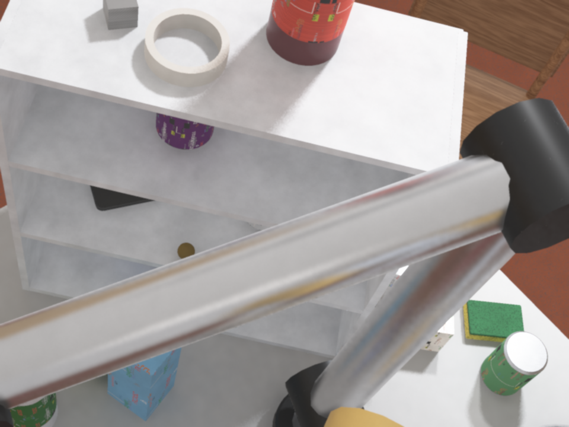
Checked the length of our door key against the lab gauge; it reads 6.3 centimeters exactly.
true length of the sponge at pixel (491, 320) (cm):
10.4
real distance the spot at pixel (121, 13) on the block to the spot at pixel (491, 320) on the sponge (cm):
86.3
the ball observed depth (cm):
126.3
